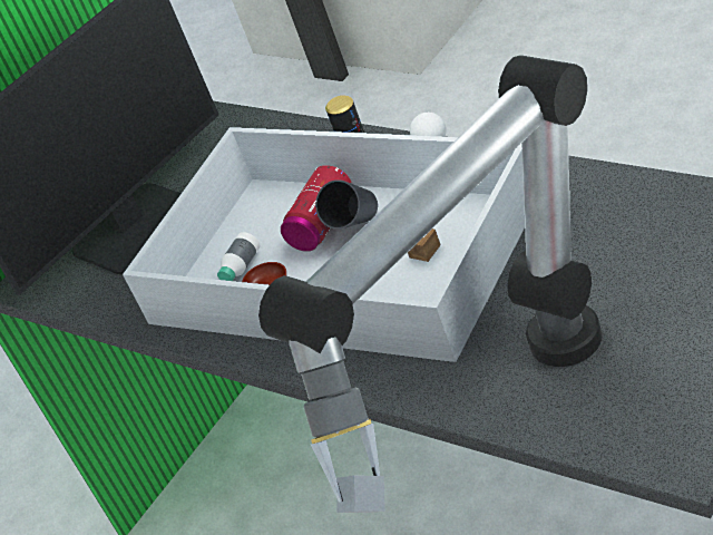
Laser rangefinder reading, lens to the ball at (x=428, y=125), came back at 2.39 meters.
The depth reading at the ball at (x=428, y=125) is 2.39 meters.
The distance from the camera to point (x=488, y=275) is 2.13 meters.
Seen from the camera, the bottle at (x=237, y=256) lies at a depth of 2.31 meters.
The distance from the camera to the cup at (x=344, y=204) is 2.33 meters.
